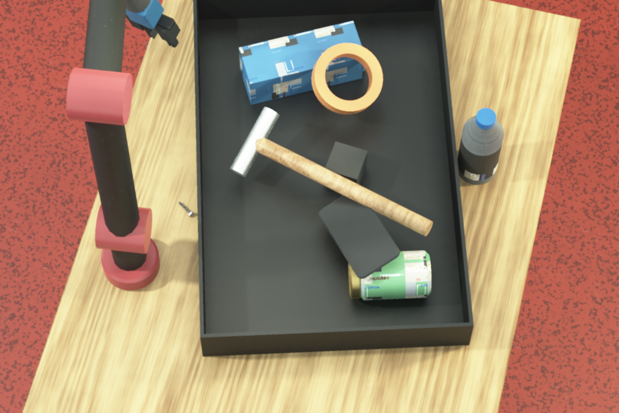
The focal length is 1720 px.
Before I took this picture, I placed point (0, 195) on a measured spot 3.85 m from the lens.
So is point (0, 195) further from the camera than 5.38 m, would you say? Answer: no
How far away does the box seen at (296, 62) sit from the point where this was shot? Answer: 2.86 m
